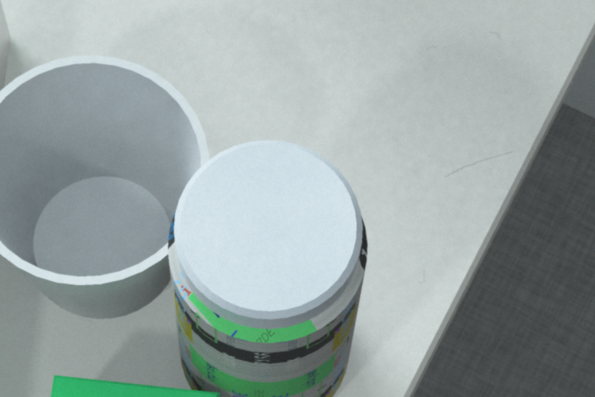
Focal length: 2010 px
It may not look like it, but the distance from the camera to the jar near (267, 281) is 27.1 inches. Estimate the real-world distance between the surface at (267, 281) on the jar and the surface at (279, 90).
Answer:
It comes to 8.4 inches.
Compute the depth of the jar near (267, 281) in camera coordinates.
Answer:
27.1 inches, going by the figure you gave.
